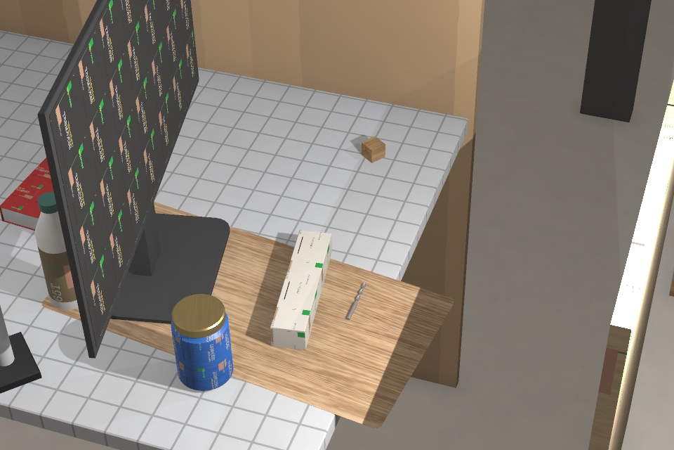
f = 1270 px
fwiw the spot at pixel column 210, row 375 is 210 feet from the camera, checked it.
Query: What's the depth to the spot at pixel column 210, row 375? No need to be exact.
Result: I think there's been a mix-up: it looks like 5 feet, not 210 feet.
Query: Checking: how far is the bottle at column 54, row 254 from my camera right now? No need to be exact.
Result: ~6 feet
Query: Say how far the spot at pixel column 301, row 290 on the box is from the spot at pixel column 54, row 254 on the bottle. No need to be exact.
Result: ~1 foot
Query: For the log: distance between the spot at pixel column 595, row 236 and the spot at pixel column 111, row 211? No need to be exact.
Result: ~5 feet
